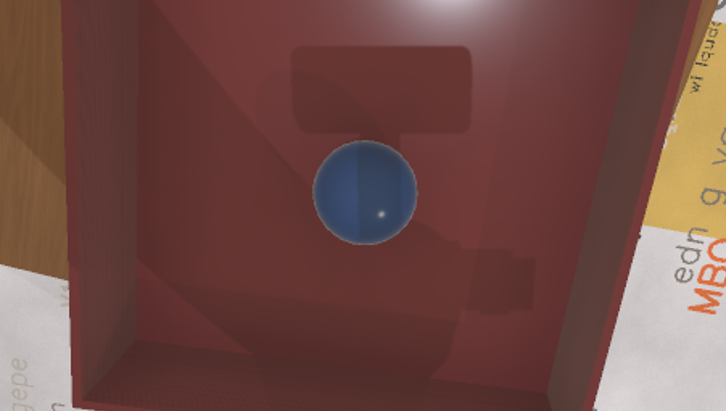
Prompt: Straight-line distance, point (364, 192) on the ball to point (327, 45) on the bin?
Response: ~6.9cm

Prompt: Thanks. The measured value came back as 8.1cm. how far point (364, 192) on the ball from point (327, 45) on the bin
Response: 8.1cm

